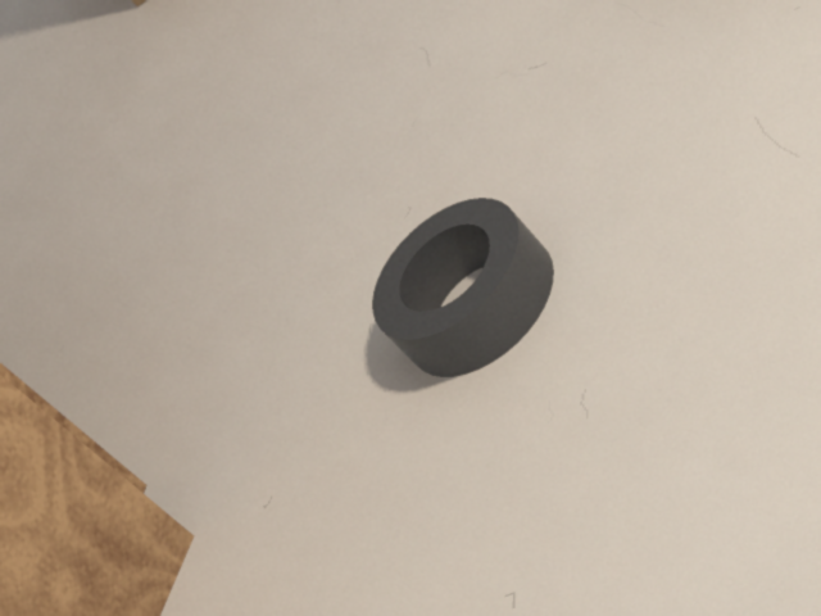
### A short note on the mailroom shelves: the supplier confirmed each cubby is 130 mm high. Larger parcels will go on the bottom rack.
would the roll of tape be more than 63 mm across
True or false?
False.

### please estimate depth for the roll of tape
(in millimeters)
~571 mm.

